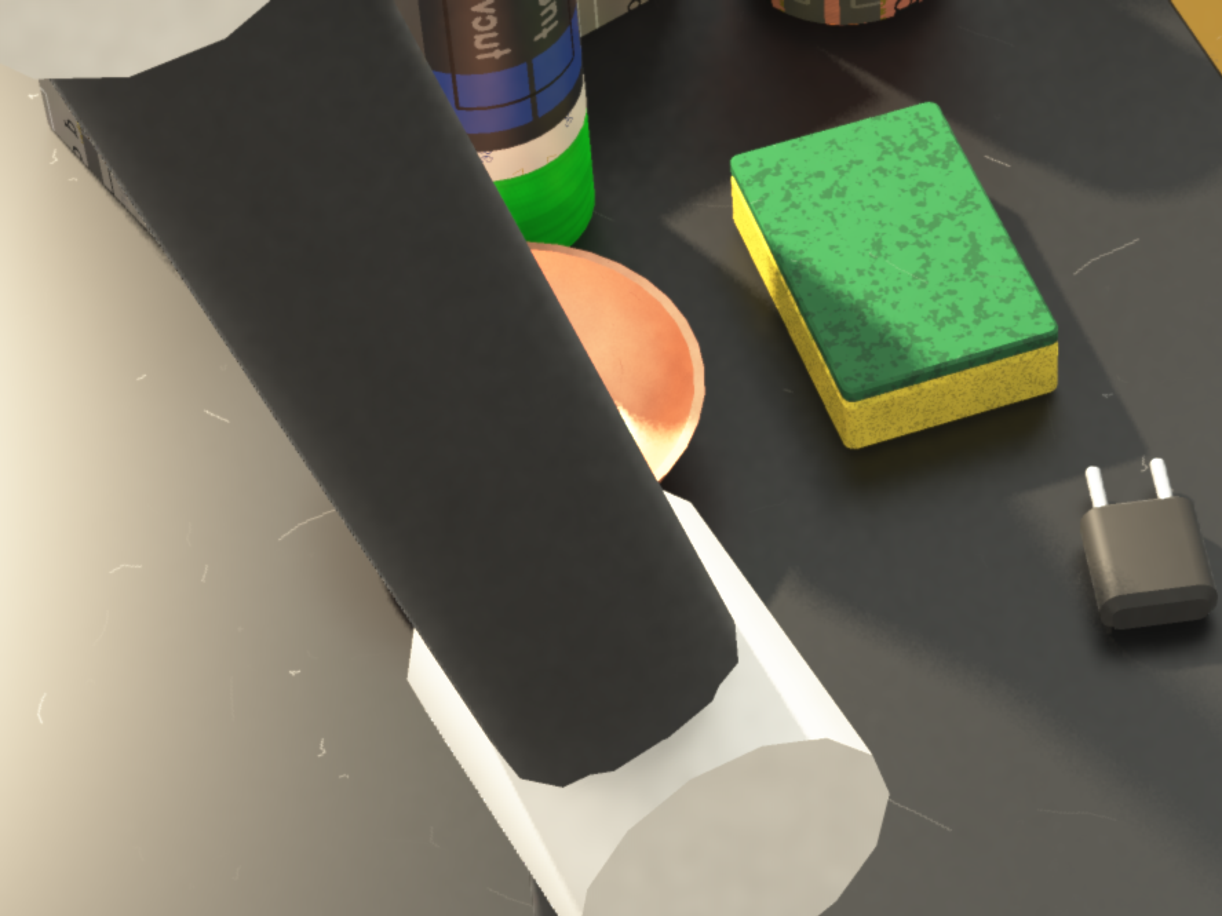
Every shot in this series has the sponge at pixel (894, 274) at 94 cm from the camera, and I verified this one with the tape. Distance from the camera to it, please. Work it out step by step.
Distance from the camera = 94.0 cm (from the question)
There's nothing to calculate: the depth is 94.0 cm.
